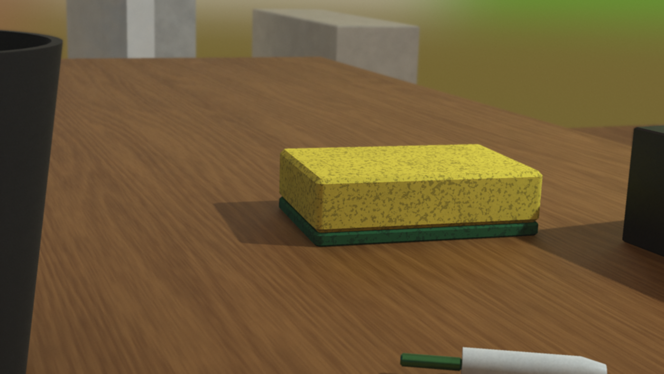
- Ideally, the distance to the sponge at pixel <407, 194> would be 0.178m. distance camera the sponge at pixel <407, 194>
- It's about 0.424m away.
